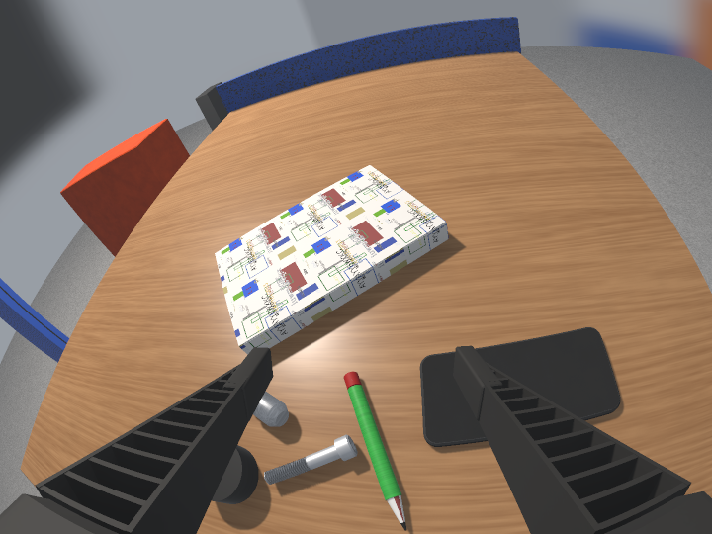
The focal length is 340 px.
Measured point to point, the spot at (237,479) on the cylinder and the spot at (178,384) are 15.3cm apart.
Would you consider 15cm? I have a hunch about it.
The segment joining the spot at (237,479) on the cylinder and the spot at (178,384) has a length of 15.3cm.
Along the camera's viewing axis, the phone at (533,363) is 22.9cm out.
